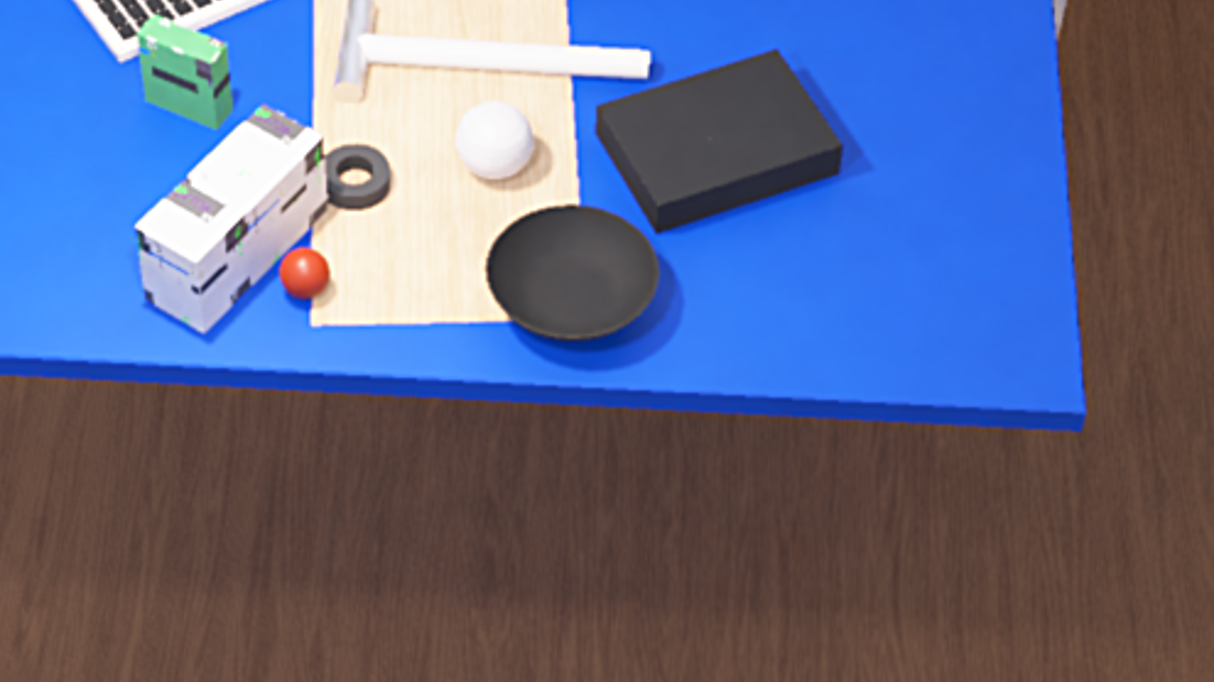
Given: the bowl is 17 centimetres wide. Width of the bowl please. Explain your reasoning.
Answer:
Actual size ≈ 17.0 cm (your figure)
There's nothing to calculate: the width is 17.0 cm.
